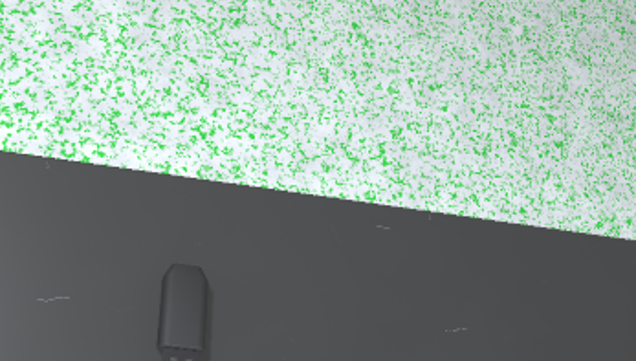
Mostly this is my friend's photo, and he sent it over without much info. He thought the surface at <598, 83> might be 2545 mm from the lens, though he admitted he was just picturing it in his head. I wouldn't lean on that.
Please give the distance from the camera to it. The surface at <598, 83> sits about 1952 mm away.
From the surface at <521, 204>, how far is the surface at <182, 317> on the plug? It comes to 1427 mm.
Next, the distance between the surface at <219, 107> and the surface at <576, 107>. 868 mm or so.
